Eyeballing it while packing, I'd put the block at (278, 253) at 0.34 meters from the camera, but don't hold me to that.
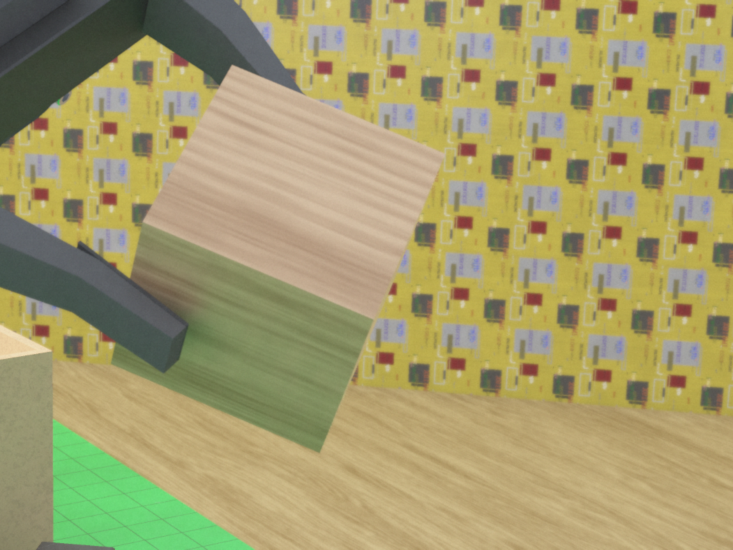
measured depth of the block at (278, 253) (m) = 0.36
